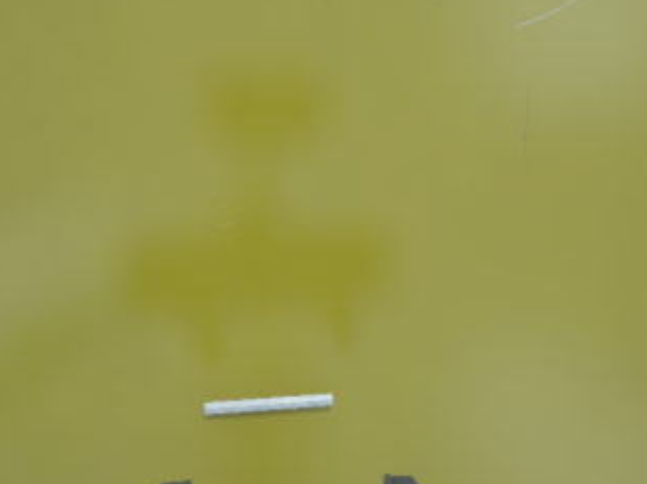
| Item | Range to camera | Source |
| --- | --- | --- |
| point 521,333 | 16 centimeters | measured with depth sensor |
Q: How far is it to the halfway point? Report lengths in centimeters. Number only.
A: 8
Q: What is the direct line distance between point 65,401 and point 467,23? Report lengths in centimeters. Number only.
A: 15.6
